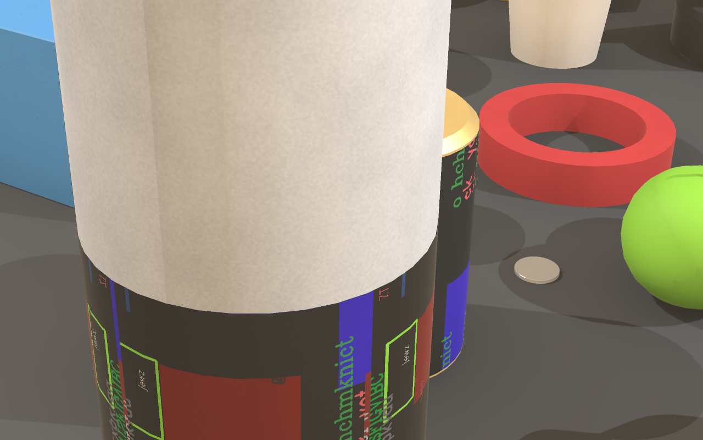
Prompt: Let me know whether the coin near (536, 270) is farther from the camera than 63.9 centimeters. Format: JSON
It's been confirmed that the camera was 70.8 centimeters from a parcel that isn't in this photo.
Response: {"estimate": false}

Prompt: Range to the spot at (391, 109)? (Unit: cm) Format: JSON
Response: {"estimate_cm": 23.9}

